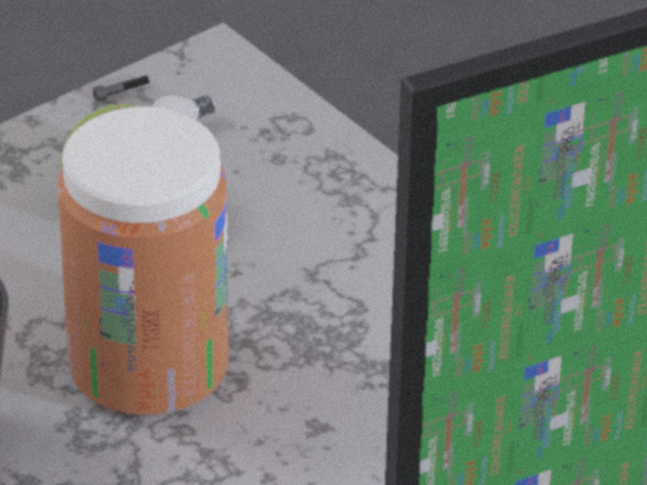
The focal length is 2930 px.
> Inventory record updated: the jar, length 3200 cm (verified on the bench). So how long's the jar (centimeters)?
That 3200 cm doesn't fit this picture. I'd estimate 16 cm.
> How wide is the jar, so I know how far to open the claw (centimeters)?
Just about 8 cm.
